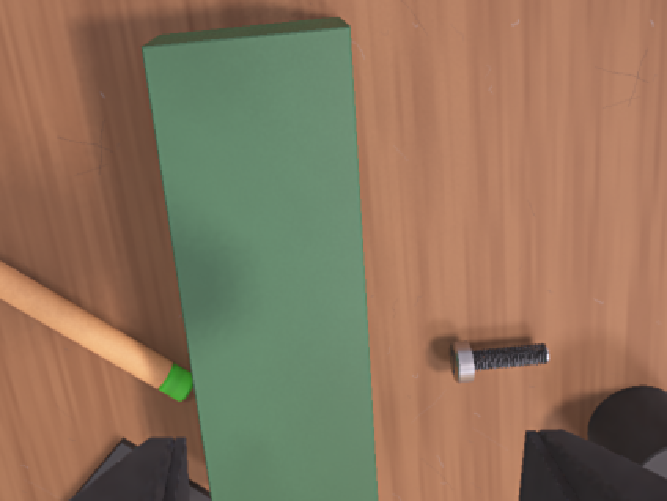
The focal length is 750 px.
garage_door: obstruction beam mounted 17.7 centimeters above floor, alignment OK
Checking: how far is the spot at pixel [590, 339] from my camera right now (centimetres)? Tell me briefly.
Somewhere near 29.1 centimeters.
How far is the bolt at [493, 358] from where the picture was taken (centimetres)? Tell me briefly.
Somewhere near 27.9 centimeters.
